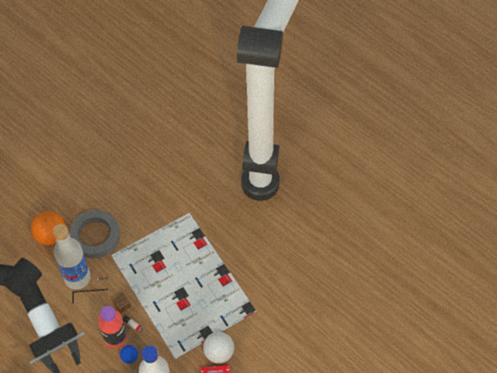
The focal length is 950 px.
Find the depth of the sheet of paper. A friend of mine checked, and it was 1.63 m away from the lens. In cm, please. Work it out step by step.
Depth = 163.0 cm (from the question)
There's nothing to calculate: the depth is 163.0 cm.
